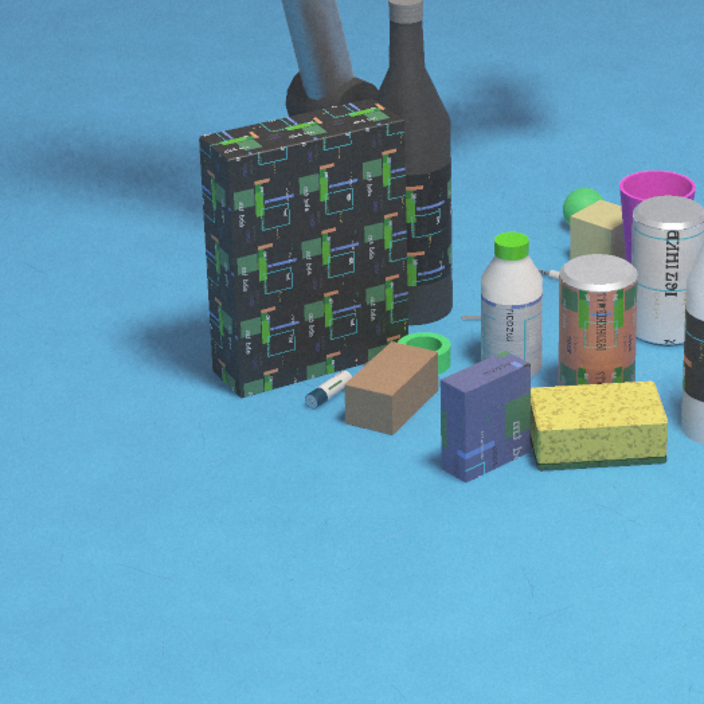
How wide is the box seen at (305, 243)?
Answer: About 0.18 m
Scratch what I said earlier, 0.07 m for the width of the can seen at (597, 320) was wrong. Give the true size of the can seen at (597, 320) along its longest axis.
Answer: About 0.11 m
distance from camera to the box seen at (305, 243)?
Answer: About 2.06 m
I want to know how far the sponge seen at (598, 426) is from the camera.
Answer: About 1.97 m
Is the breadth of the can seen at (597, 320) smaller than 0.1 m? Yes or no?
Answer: Yes
